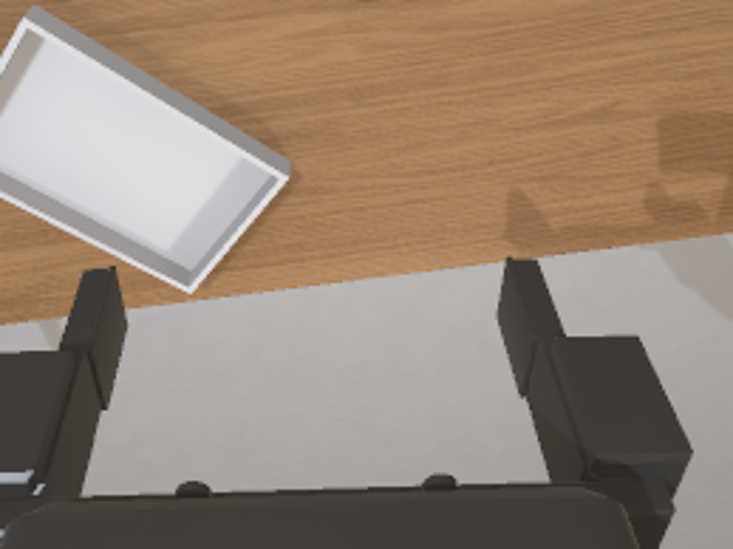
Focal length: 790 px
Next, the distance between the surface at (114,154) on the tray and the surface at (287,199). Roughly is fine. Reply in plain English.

The distance is about 14 cm.

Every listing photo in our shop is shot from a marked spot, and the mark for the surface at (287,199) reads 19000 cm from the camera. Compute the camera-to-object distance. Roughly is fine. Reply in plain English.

Roughly 62 cm. The 19000 cm figure must have the wrong number or unit.

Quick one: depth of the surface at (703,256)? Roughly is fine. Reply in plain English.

I'd say 186 cm.

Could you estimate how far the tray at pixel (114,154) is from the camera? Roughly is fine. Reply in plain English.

Looks like 58 cm.

